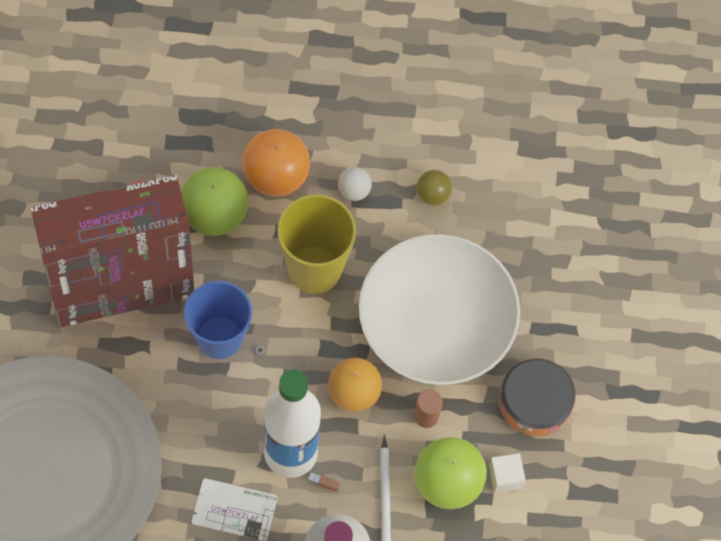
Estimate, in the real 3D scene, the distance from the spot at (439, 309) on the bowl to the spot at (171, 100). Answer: About 0.42 m.
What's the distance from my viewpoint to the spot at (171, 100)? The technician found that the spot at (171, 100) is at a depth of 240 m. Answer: About 2.51 m, going by the photo. Is 240 m a typo?
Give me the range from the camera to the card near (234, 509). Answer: The depth is 2.31 m.
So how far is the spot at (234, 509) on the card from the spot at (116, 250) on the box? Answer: 0.32 m or so.
